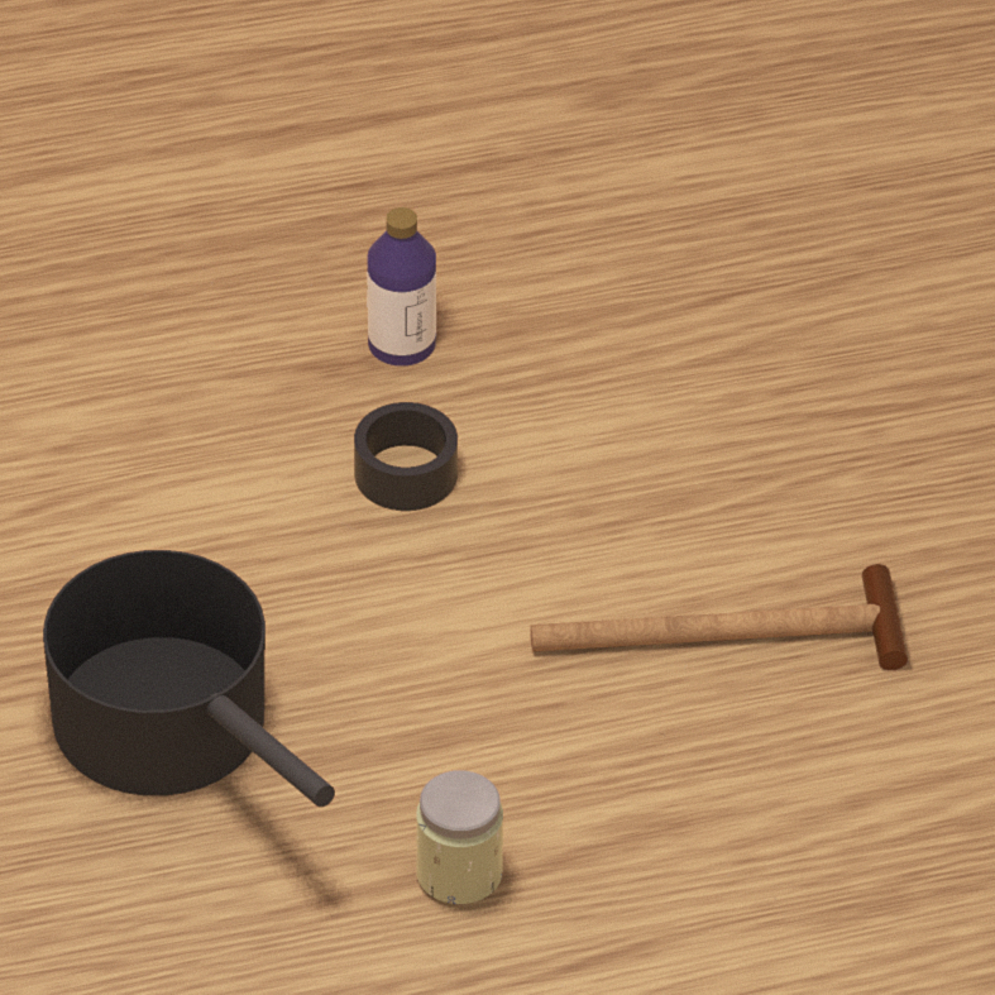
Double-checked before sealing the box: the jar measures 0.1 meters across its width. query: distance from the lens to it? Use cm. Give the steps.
Actual span = 10.0 cm (from the question)
Edge pixels: (416, 836), (502, 836)
Span in pixels = 502 - 416 = 86 px
Focal length ≈ 5350 px
Distance = focal length · actual span / span in pixels = 5350 · 10.0 / 86 = 622.1 cm
